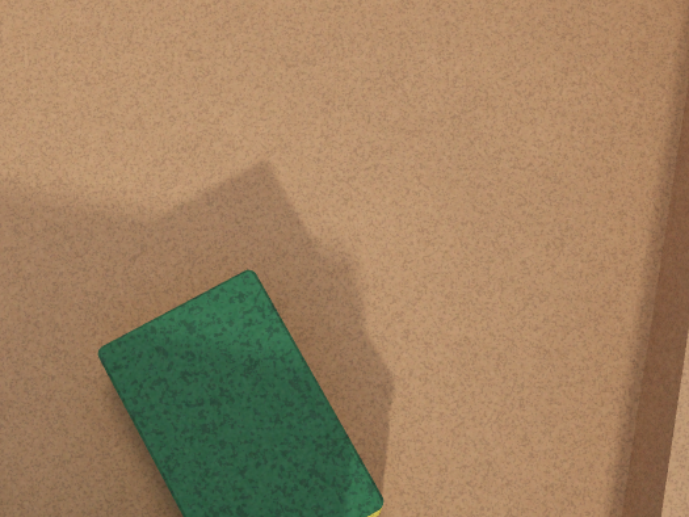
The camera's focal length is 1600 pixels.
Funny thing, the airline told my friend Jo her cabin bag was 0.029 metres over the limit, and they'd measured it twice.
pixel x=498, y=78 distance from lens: 0.61 metres
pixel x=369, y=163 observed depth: 0.599 metres
